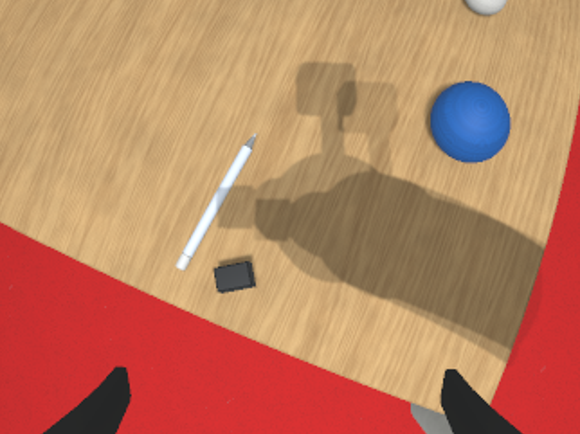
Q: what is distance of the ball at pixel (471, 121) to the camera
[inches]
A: 13.4
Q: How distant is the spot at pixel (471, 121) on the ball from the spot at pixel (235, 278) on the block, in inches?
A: 8.5
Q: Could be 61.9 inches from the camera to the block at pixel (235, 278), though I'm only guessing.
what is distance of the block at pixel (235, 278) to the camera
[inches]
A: 14.8
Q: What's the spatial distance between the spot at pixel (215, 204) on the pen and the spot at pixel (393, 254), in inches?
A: 6
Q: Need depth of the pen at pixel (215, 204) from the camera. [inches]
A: 15.8
